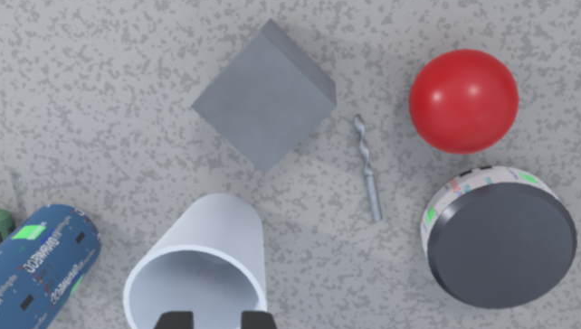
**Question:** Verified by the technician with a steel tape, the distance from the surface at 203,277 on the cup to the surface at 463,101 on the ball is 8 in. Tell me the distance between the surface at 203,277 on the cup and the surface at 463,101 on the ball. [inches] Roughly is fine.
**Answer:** 8

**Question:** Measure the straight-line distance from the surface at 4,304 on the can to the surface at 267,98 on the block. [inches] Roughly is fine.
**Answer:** 7

